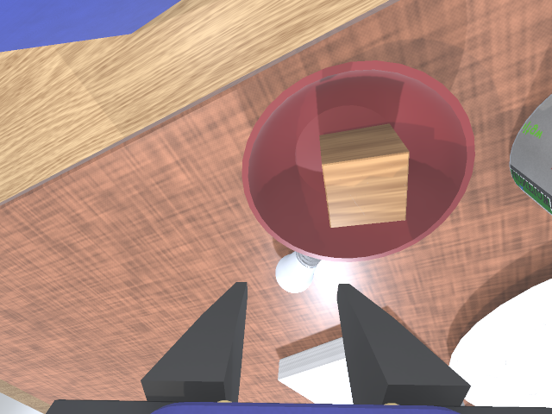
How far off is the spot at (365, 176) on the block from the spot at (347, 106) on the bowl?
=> 4.3 cm
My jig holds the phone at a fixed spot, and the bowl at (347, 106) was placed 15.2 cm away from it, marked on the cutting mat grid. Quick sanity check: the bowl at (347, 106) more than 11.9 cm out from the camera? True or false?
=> true
